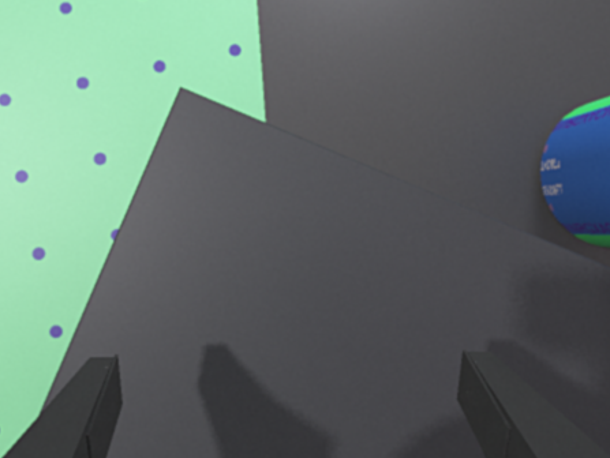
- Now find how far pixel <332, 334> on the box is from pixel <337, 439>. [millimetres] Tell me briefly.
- approx 39 mm
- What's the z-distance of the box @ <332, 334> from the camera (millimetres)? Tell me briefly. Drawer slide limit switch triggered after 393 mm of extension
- Maybe 233 mm.
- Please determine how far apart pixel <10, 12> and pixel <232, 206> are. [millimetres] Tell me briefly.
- Around 160 mm, point to point.
